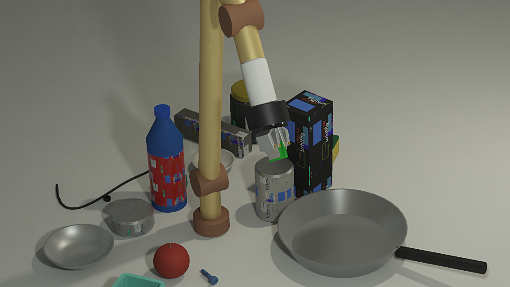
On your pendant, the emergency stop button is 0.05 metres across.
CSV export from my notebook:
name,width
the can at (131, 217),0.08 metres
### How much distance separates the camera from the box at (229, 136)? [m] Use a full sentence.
The z-distance from the camera to the box at (229, 136) is 2.52 metres.

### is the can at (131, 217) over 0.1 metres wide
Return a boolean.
false

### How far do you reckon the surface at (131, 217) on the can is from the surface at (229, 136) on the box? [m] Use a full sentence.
The segment joining the surface at (131, 217) on the can and the surface at (229, 136) on the box has a length of 0.3 metres.

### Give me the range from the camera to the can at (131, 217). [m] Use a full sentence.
The distance from the camera to the can at (131, 217) is 2.32 metres.

